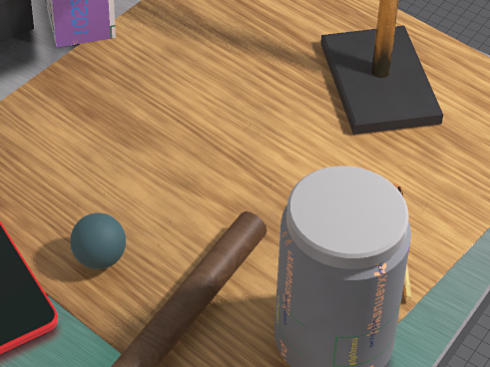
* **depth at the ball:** 1007 millimetres
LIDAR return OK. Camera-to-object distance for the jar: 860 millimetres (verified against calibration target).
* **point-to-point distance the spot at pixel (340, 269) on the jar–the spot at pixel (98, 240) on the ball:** 211 millimetres
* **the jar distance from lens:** 860 millimetres
